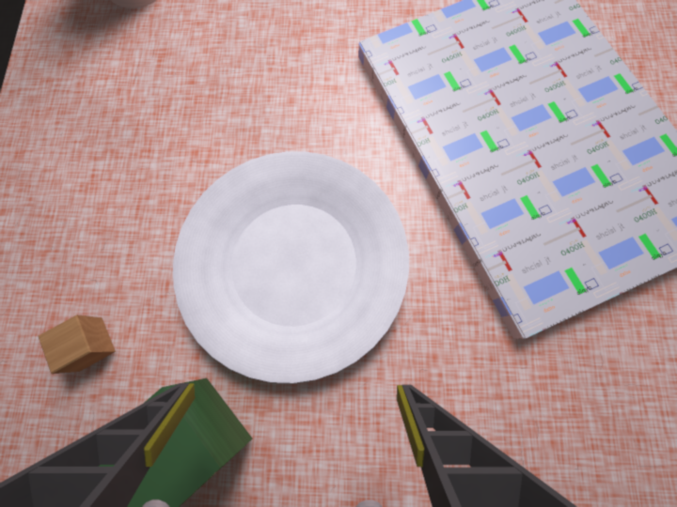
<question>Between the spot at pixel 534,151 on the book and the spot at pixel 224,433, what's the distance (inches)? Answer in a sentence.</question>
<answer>Measured in 3D, the distance from the spot at pixel 534,151 on the book to the spot at pixel 224,433 is 9.7 inches.</answer>
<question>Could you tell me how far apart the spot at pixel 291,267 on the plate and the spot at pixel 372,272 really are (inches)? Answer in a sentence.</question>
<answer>The vector from the spot at pixel 291,267 on the plate to the spot at pixel 372,272 has a length of 2 inches.</answer>
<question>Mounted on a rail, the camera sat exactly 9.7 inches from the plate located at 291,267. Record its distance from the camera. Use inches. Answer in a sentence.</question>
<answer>The distance from the camera to the plate located at 291,267 is 9.7 inches.</answer>
